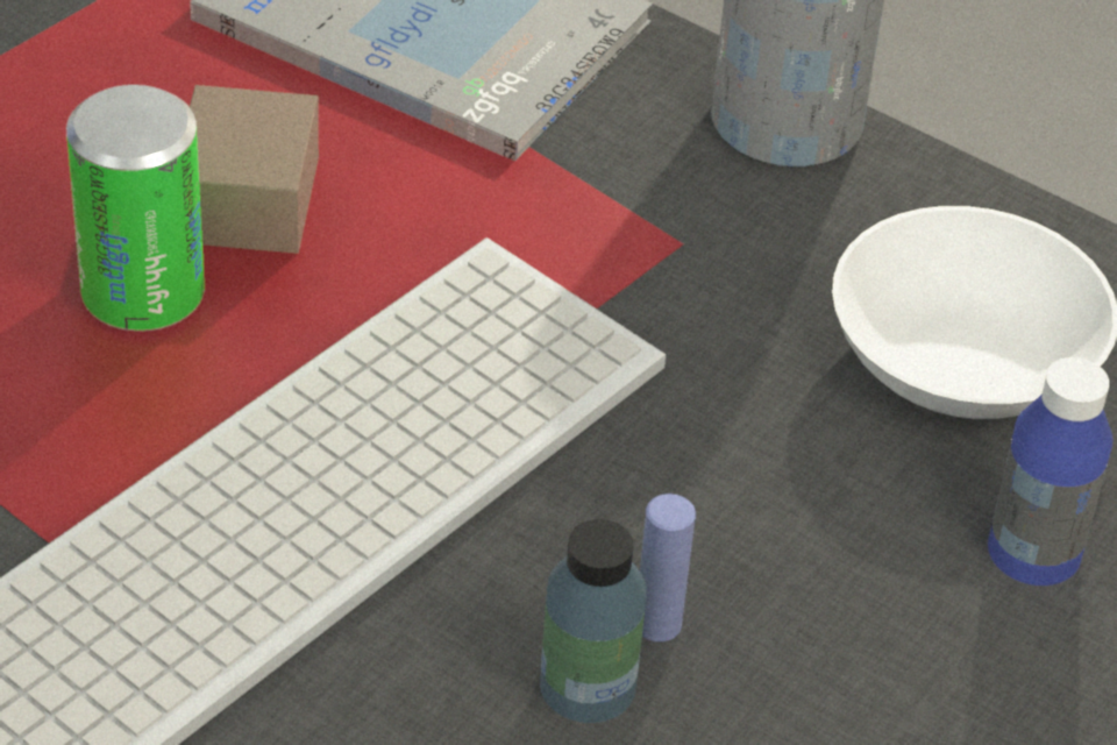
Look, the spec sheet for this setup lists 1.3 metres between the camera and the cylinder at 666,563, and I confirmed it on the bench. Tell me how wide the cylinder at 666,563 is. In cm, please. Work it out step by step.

Depth = 130.0 cm (as stated)
Opposite edges: (640, 565), (687, 570)
Apparent size = √((687 − 640)² + (570 − 565)²) = 47 px
Focal length ≈ 2870 px
Real size = depth × apparent size ÷ focal length = 130.0 × 47 ÷ 2870 = 2.1 cm
